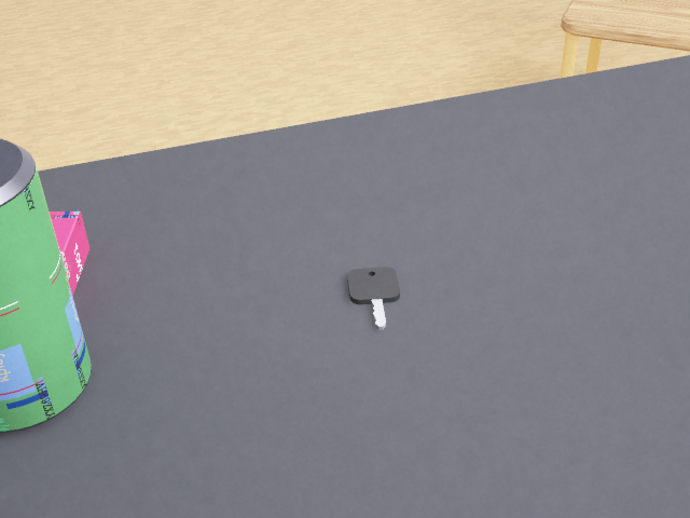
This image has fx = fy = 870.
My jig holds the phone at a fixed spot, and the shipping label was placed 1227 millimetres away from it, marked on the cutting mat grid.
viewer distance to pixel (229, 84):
2678 millimetres.
